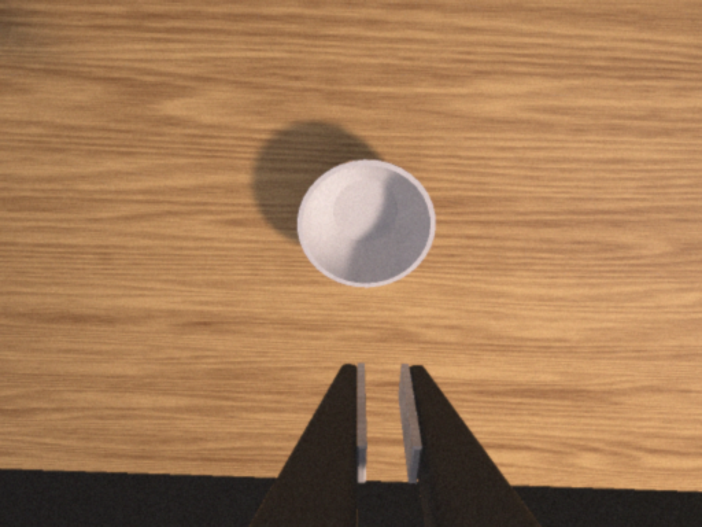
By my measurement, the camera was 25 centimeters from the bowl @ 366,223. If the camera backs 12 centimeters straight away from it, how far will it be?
37 centimeters
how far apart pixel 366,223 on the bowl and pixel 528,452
24.1 centimeters
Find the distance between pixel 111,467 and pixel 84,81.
30.7 centimeters
